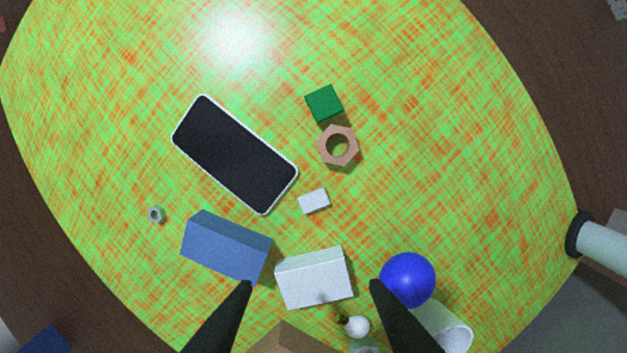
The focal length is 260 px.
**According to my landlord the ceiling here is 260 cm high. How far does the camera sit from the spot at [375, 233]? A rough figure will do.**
Approximately 29 cm

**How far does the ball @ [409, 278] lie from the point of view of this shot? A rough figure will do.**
Approximately 24 cm

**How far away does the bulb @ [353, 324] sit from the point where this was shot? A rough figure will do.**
Approximately 29 cm

